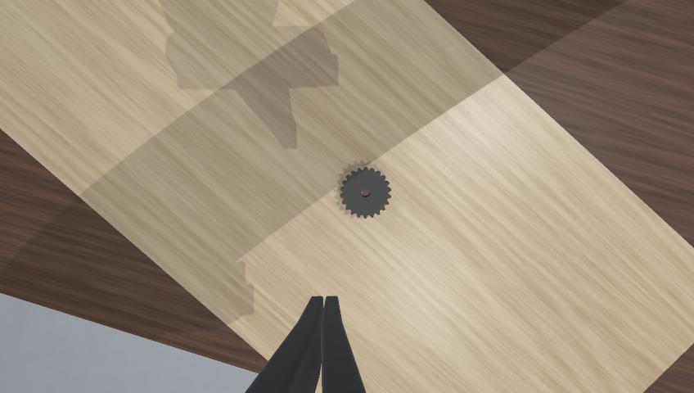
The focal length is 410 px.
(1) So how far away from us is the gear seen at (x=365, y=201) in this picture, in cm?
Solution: 33.9
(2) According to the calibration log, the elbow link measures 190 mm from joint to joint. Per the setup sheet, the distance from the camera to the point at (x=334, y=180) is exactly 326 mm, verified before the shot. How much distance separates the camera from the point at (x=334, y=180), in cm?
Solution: 32.6
